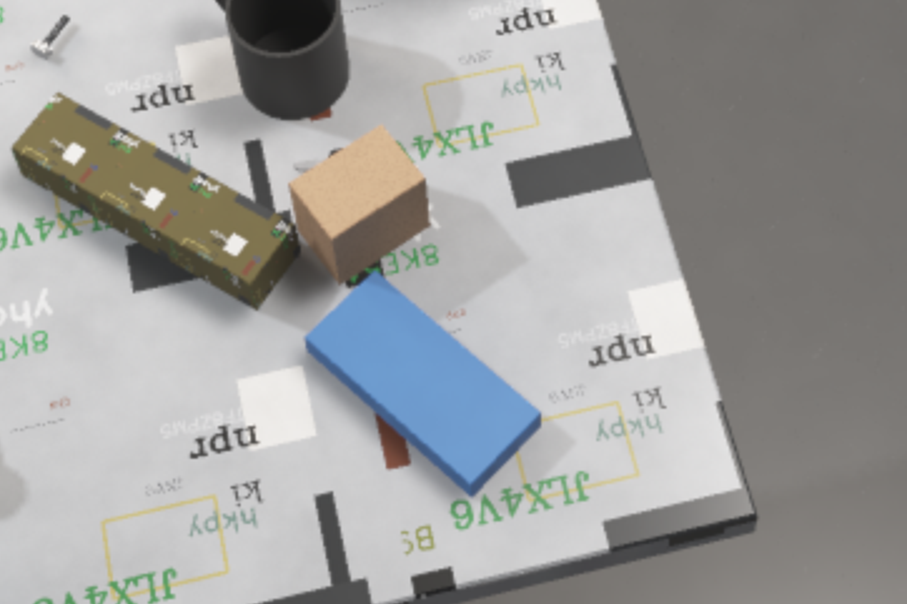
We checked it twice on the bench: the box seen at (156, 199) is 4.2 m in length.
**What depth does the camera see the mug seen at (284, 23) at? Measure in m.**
About 1.45 m.

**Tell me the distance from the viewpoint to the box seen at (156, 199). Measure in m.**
Roughly 1.35 m from the viewpoint.

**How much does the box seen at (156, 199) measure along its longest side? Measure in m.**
It looks closer to 0.19 m, so I'd double-check that 4.2 m.

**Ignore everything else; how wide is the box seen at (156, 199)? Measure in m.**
I'd estimate 0.05 m.

